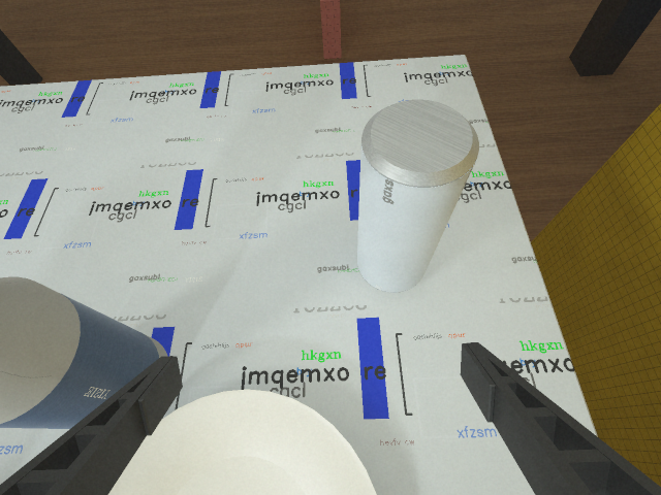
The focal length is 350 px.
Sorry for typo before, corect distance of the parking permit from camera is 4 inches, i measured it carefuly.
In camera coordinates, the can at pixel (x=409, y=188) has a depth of 6 inches.
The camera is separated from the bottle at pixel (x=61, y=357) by 6 inches.
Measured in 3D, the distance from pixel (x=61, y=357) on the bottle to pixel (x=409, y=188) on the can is 7 inches.
